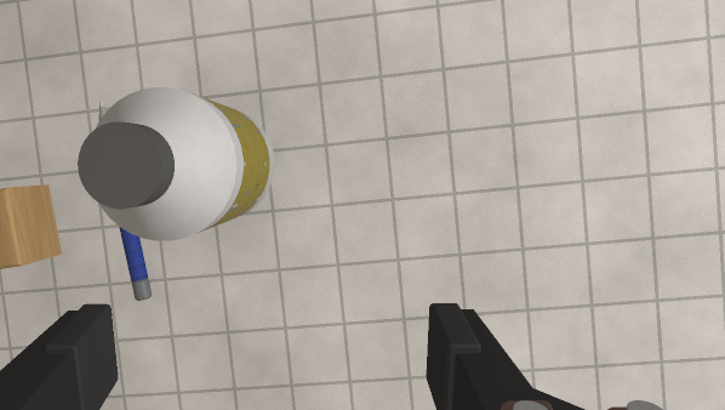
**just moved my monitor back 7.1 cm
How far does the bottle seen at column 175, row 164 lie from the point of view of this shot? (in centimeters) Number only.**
21

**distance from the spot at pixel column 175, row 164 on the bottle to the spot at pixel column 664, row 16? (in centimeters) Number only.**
25.7

